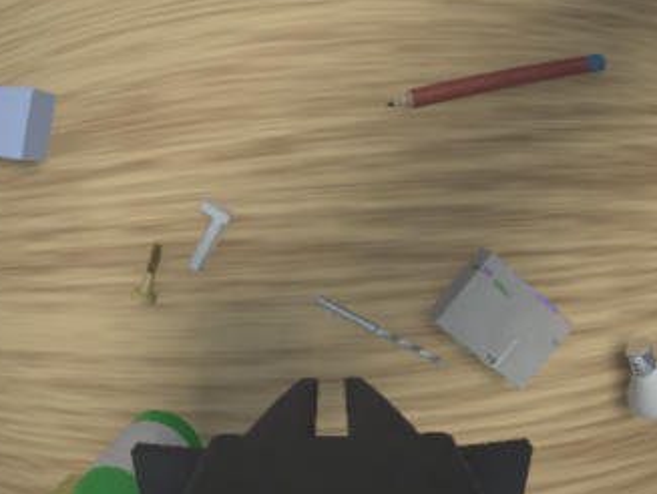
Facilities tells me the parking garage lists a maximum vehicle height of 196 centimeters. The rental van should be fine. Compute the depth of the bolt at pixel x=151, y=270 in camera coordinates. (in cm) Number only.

22.9

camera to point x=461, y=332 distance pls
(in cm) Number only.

21.5

